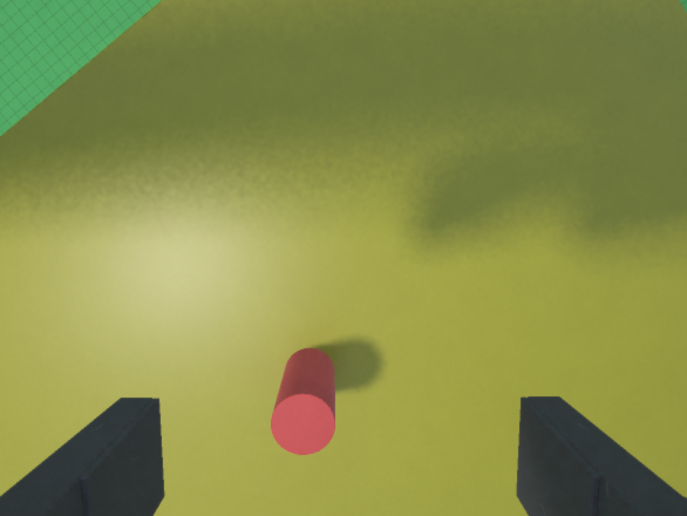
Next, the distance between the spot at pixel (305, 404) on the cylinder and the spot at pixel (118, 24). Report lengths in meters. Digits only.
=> 1.008
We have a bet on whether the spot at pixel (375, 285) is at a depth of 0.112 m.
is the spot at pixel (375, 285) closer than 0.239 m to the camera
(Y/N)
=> N.
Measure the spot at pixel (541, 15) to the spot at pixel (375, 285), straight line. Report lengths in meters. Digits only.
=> 0.213
